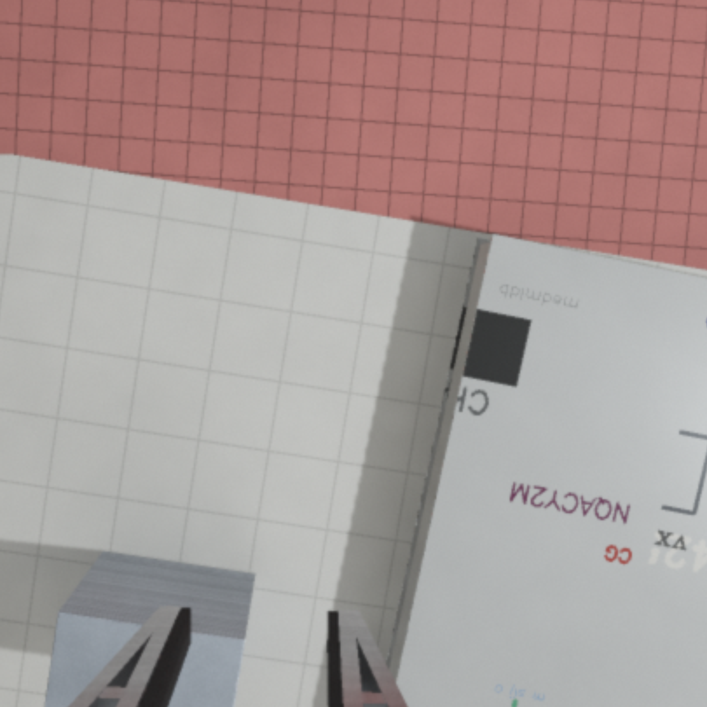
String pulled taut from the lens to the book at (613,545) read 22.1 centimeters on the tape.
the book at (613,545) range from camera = 22.1 centimeters
